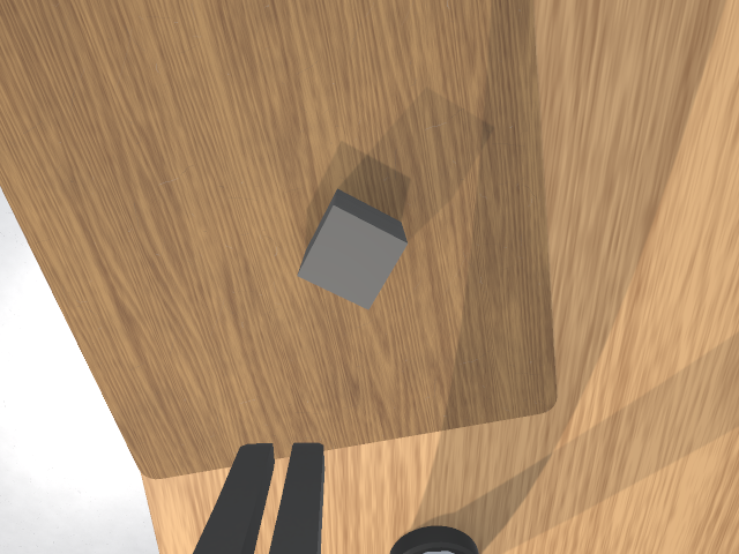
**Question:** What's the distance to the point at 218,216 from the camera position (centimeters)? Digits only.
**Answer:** 33.8

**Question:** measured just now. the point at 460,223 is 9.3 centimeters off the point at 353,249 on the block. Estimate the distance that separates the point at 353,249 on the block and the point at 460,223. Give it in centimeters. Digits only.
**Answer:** 9.3

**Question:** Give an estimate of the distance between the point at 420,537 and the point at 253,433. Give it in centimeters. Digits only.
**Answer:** 19

